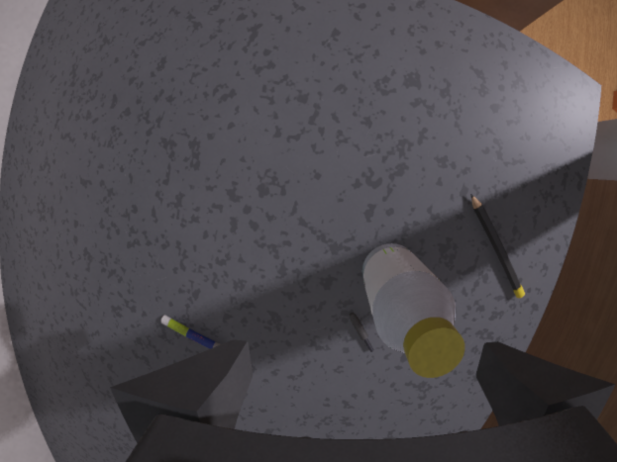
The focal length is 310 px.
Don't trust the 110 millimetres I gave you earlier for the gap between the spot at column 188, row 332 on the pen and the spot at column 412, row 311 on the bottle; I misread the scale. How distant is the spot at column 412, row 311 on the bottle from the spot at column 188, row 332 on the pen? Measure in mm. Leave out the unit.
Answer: 239
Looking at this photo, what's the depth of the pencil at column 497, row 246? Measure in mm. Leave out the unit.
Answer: 252
